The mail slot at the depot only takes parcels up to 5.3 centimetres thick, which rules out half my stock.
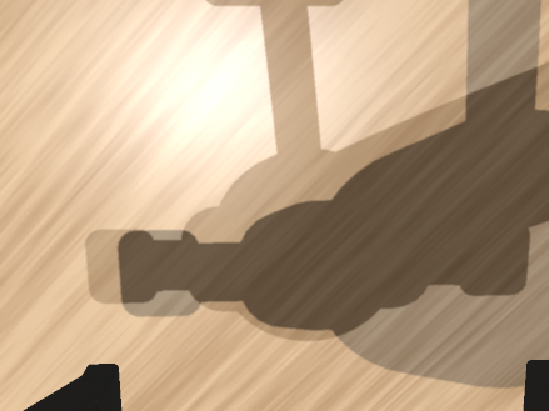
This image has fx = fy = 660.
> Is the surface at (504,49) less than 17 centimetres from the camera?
Nope.
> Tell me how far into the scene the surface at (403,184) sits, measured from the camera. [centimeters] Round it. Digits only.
24
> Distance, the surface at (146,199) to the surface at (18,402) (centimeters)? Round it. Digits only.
10
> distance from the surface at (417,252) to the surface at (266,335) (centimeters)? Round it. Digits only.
6
